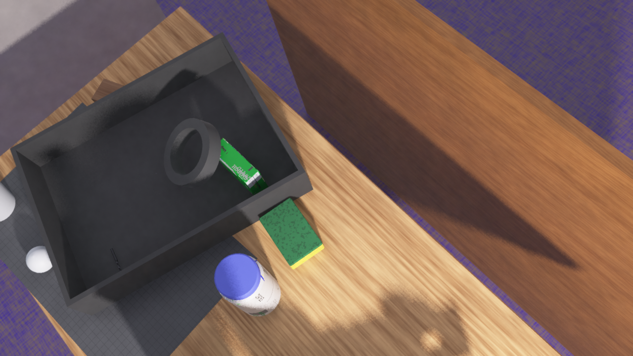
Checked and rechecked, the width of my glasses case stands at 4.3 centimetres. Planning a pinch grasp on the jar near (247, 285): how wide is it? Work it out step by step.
Distance from the camera ≈ 83.0 cm
Endpoints: (230, 302), (264, 268)
Span in pixels = √((264 − 230)² + (302 − 268)²) = 48 px
Focal length ≈ 620 px
Real span = distance from the camera × span in pixels / focal length = 83.0 × 48 / 620 = 6.4 cm
